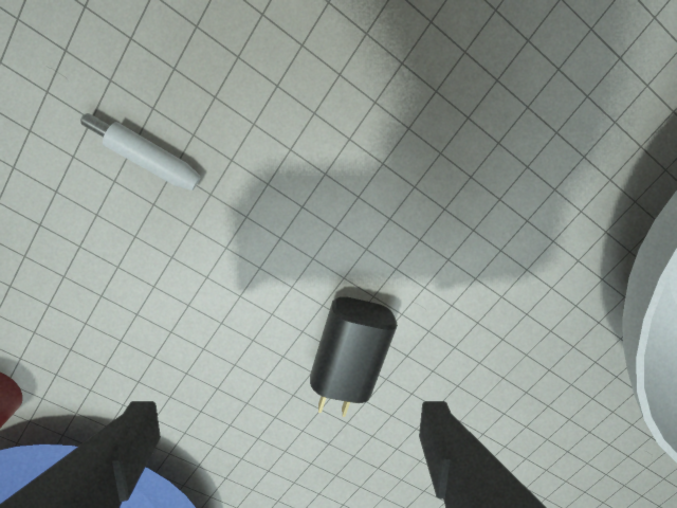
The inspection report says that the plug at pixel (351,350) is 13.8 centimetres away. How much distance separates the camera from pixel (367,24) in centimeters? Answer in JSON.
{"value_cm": 11.8}
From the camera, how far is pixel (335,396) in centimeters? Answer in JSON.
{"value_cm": 14.5}
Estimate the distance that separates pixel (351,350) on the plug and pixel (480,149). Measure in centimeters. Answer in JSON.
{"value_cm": 7.7}
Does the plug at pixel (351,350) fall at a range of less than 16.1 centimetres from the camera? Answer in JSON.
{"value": true}
